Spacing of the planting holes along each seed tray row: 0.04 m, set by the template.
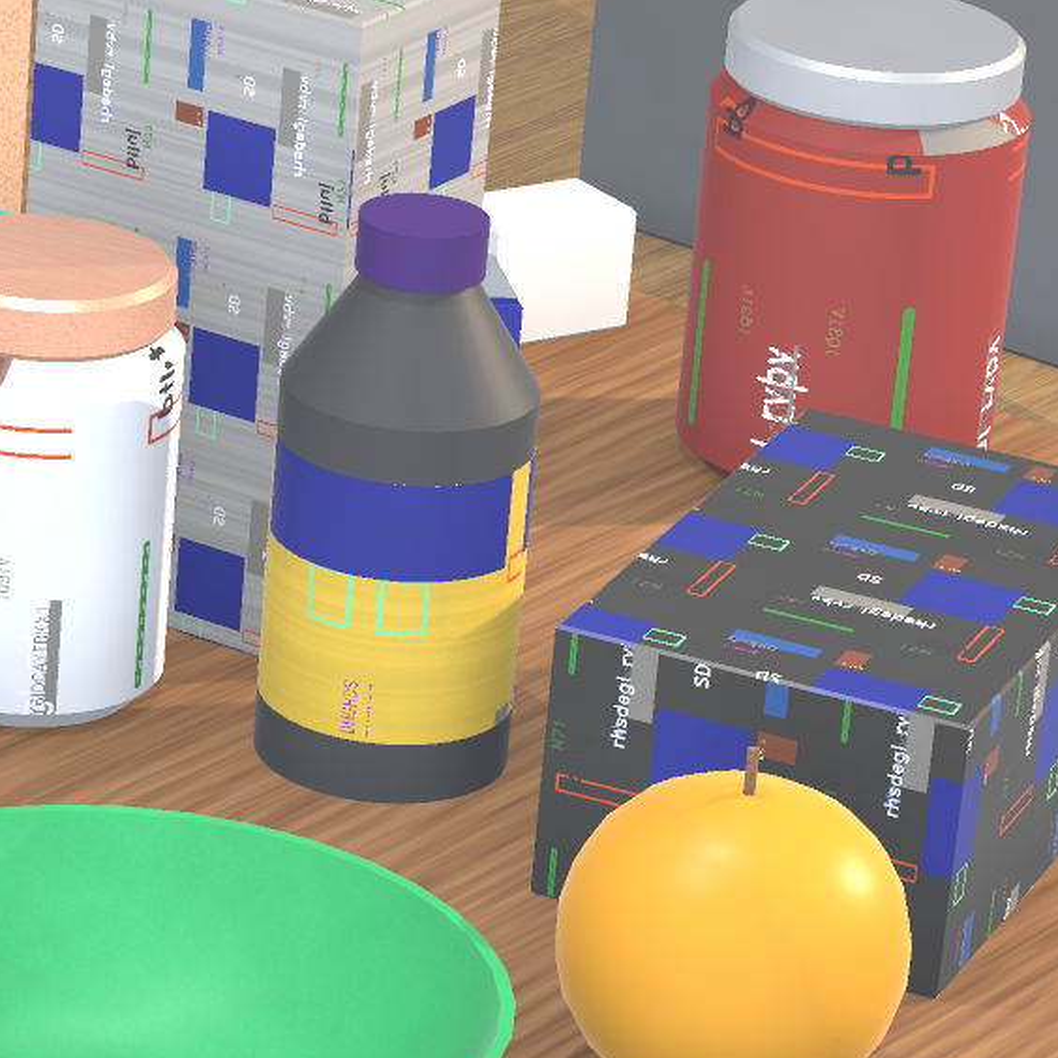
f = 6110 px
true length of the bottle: 0.14 m.
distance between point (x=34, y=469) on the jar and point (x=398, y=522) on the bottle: 0.09 m.
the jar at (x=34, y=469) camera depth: 1.4 m.
